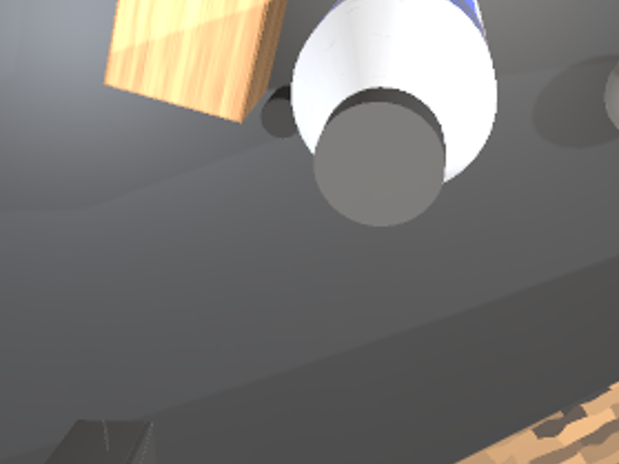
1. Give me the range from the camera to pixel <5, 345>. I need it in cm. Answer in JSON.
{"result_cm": 45.7}
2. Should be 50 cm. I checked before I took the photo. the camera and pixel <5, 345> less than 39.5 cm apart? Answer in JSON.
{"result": false}
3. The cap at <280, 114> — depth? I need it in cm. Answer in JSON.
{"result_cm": 39.2}
